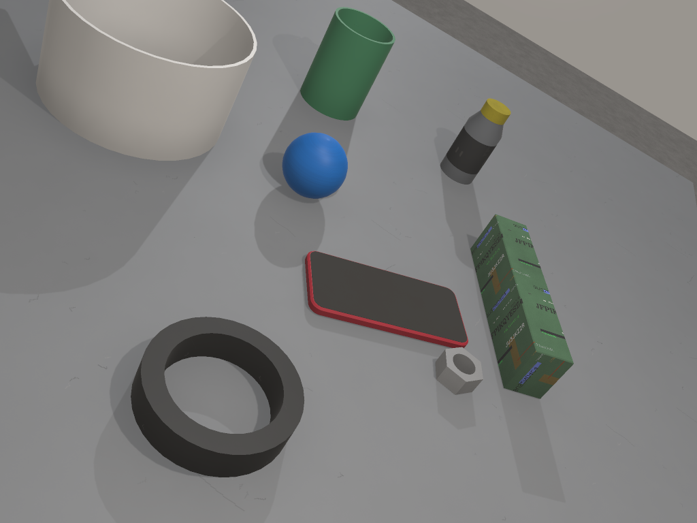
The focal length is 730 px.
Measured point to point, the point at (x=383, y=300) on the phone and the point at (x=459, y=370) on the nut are 85 mm apart.
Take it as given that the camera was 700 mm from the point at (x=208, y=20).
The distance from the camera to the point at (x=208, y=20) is 700 mm.
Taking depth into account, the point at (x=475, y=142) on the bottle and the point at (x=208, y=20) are 312 mm apart.
